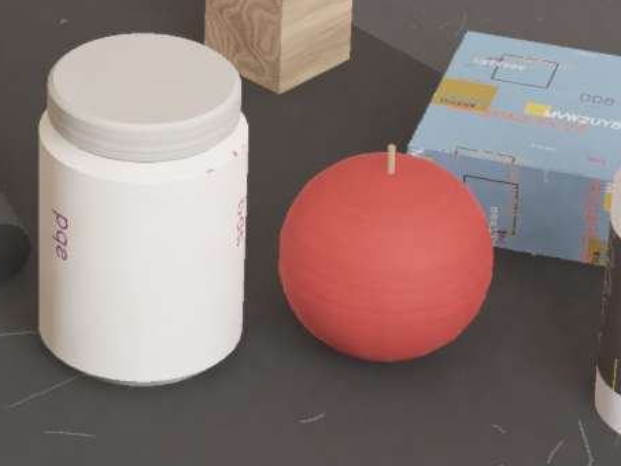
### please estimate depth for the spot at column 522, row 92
149 centimeters.

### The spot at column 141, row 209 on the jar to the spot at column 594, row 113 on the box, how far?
22 centimeters.

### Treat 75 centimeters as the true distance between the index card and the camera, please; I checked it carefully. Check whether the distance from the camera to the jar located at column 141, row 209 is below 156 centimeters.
Yes.

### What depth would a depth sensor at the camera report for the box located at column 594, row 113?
148 centimeters.

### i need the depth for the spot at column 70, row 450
135 centimeters.

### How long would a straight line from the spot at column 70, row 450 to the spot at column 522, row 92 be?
25 centimeters.

